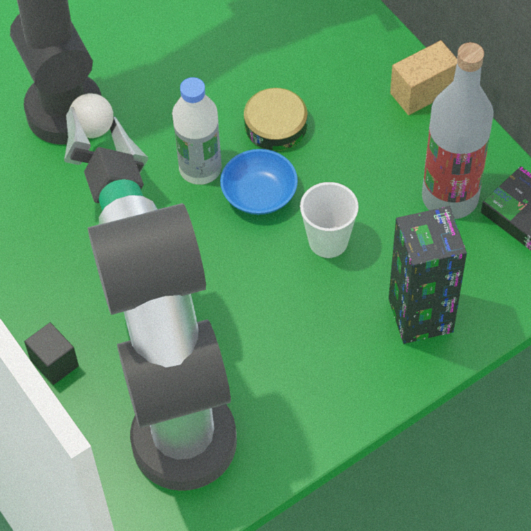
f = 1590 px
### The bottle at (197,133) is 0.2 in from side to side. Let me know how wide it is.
That 0.2 in doesn't fit this picture. I'd estimate 0.2 ft.

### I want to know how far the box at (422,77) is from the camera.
Somewhere near 7 ft.

